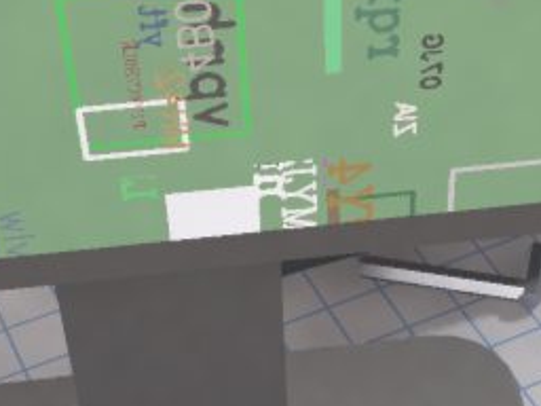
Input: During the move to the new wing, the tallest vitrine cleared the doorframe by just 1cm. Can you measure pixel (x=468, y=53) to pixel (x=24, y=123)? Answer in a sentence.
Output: The Euclidean distance from pixel (x=468, y=53) to pixel (x=24, y=123) measures 9.4cm.
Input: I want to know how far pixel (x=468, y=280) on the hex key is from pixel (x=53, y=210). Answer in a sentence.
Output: Measured point to point, pixel (x=468, y=280) on the hex key and pixel (x=53, y=210) are 23.4cm apart.
